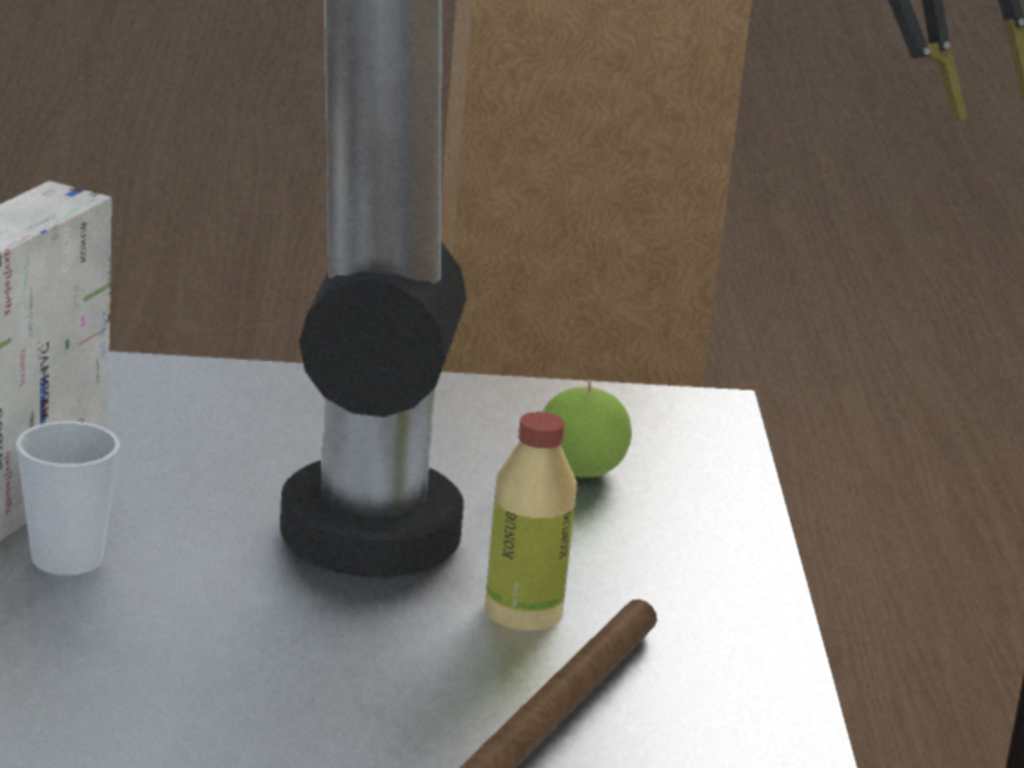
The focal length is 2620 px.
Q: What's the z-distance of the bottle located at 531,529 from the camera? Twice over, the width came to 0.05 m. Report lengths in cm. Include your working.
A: True size ≈ 5.0 cm, as given
Endpoints: (493, 517), (572, 524)
Apparent size = √((572 − 493)² + (524 − 517)²) = 79 px
Depth = focal length × true size ÷ apparent size = 2620 × 5.0 ÷ 79 = 165.8 cm
